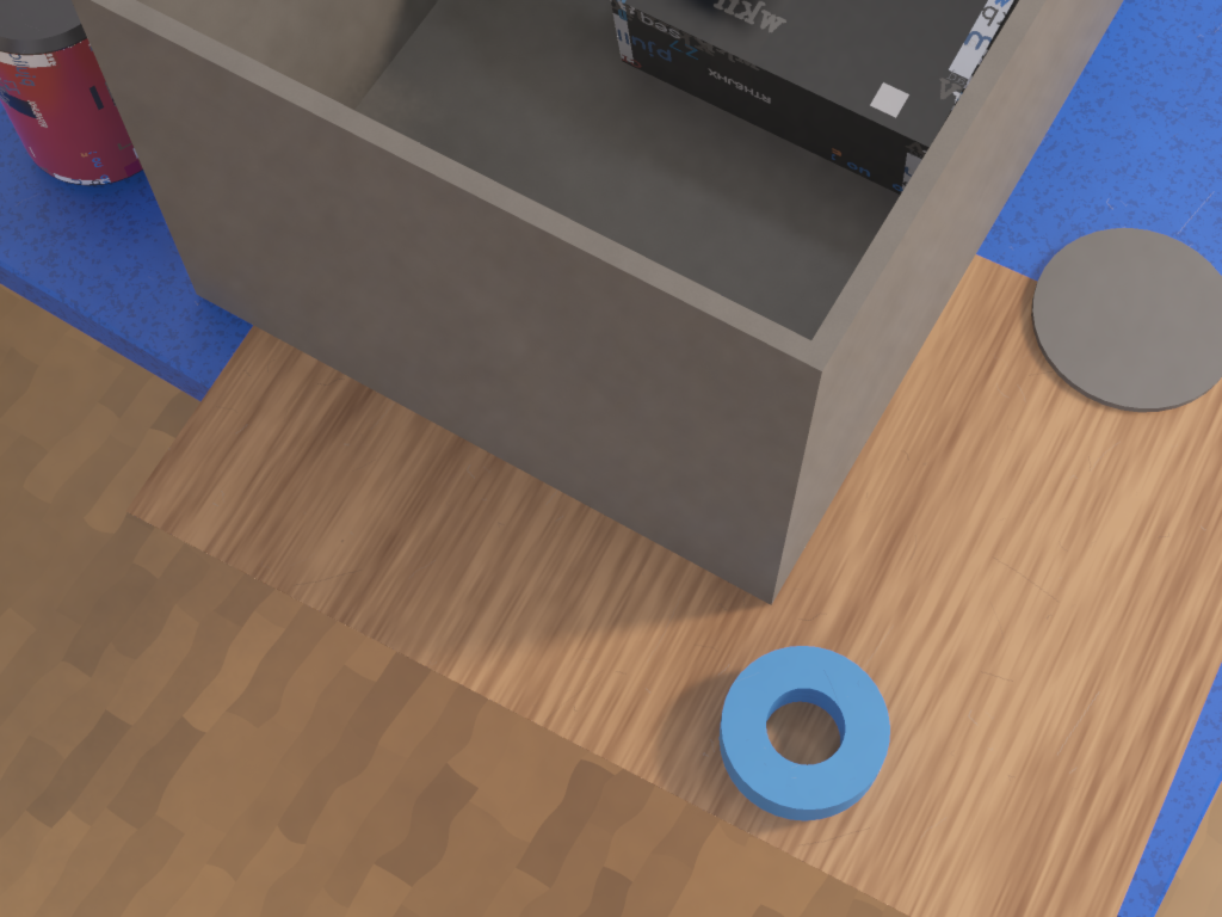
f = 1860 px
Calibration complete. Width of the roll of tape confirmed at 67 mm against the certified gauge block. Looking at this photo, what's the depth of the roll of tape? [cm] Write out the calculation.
Physical size ≈ 6.7 cm (as stated)
Opposite edges: (727, 695), (879, 770)
Size in the image = √((879 - 727)² + (770 - 695)²) = 169 px
Distance from the camera = focal length × physical size / size in the image = 1860 × 6.7 / 169 = 73.7 cm
